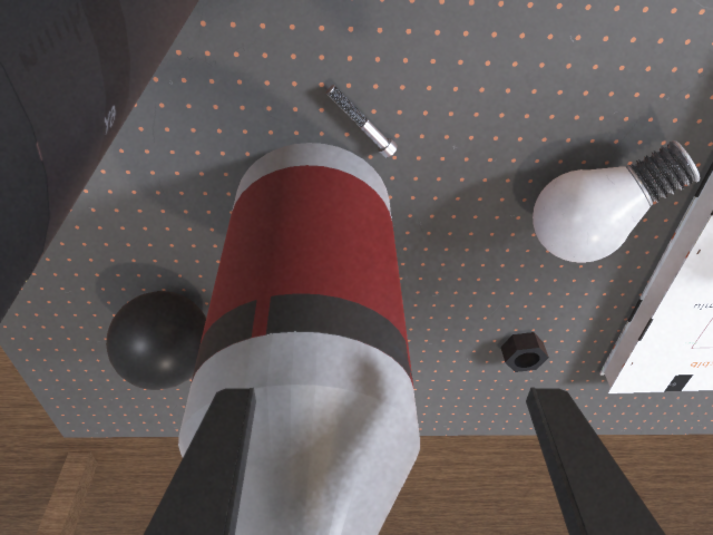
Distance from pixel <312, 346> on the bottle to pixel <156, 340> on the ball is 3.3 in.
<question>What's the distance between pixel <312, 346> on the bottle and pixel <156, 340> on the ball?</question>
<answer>3.3 in</answer>
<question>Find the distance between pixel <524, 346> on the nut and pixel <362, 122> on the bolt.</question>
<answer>4.4 in</answer>
